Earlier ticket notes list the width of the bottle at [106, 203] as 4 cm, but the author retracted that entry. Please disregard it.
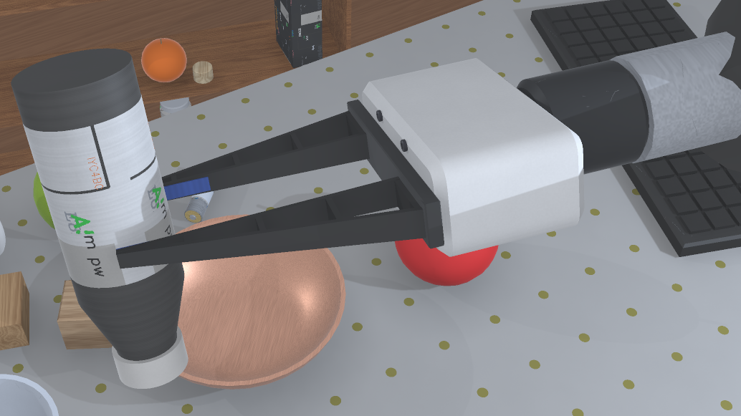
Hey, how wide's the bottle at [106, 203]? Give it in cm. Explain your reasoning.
Distance ≈ 35.9 cm
Endpoints: (56, 233), (167, 206)
Size in pixels = √((167 − 56)² + (233 − 206)²) = 114 px
Focal length ≈ 940 px
Actual size = distance × size in pixels ÷ focal length = 35.9 × 114 ÷ 940 = 4.4 cm
